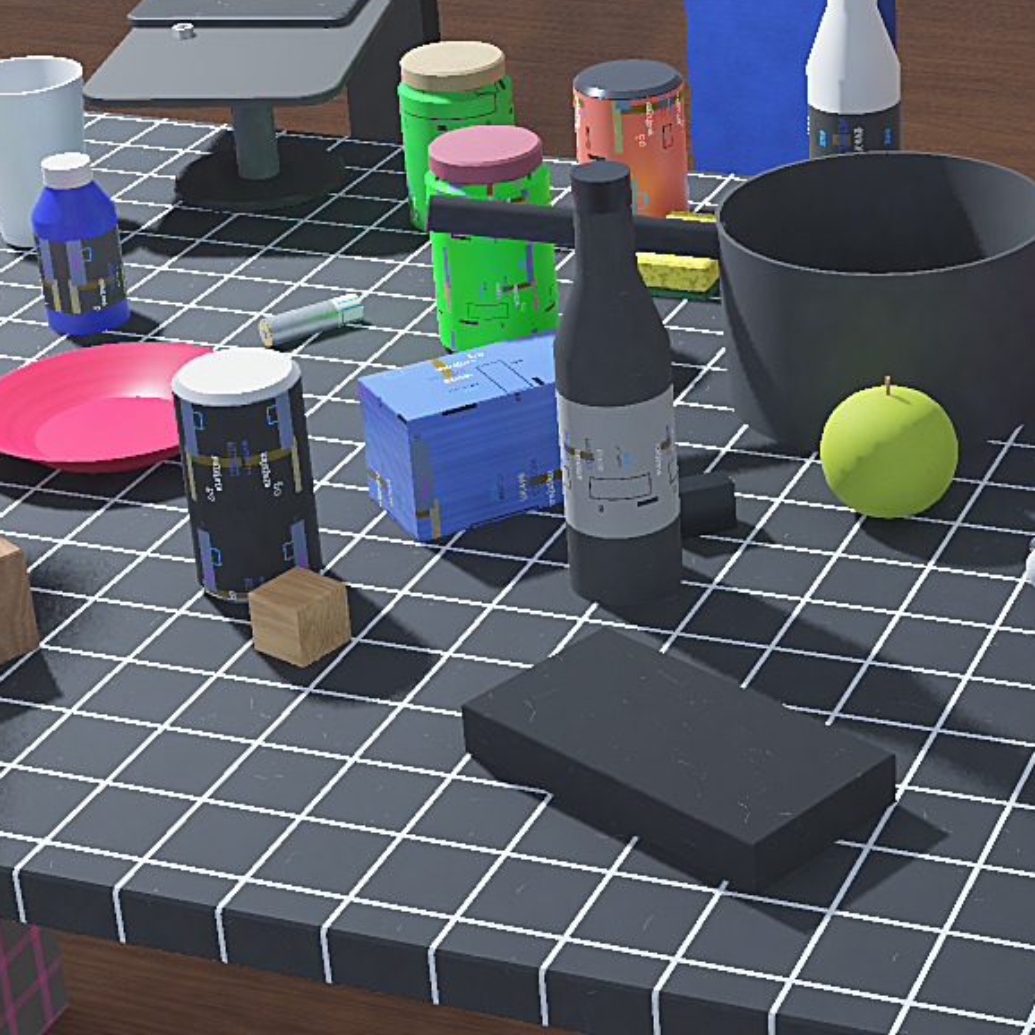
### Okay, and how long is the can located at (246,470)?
About 0.12 m, I think.

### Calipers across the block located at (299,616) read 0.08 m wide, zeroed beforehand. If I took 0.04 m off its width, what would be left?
That comes to 0.04 m.

